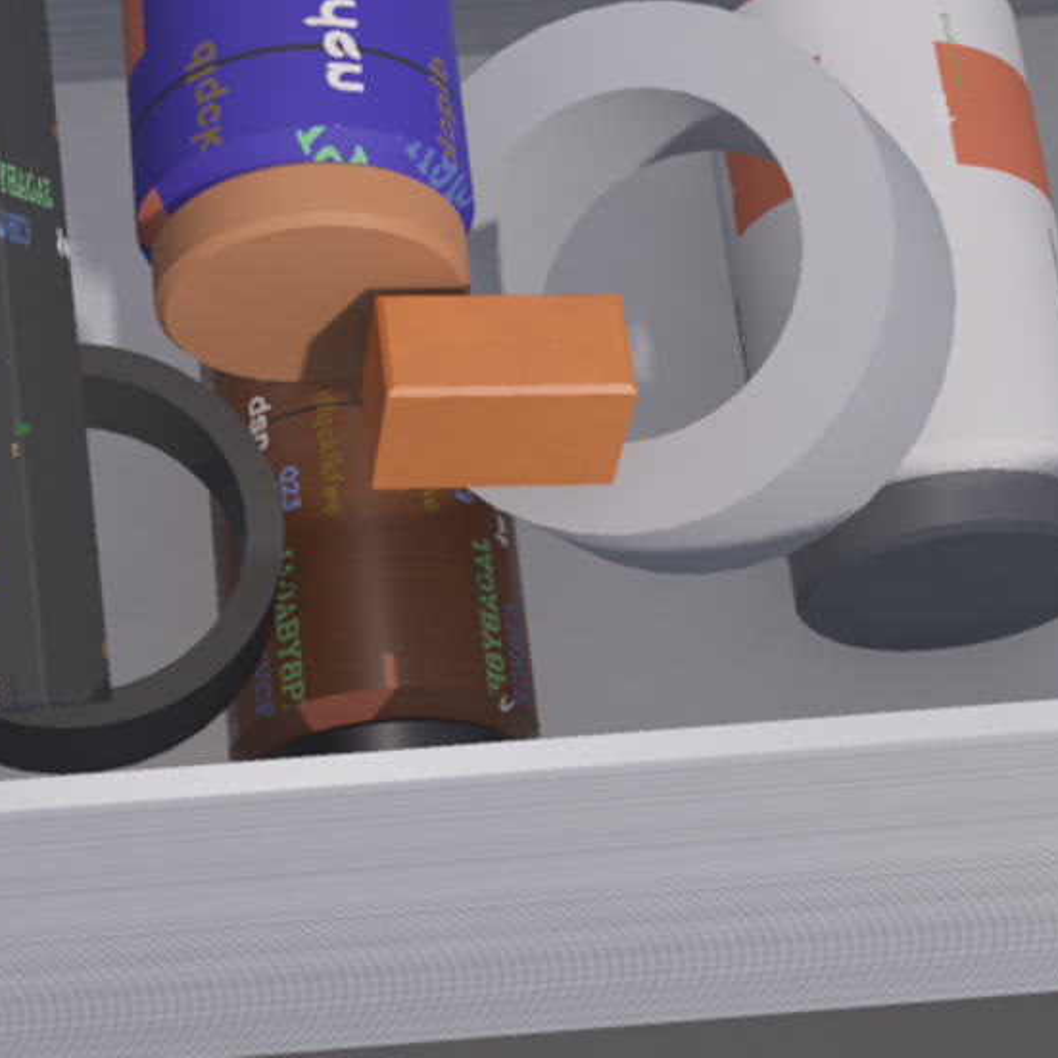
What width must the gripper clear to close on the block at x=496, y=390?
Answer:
39 mm
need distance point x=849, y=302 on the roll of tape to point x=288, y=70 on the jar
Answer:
122 mm
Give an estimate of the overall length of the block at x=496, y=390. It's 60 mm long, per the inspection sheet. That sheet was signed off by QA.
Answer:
60 mm
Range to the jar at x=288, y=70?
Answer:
736 mm
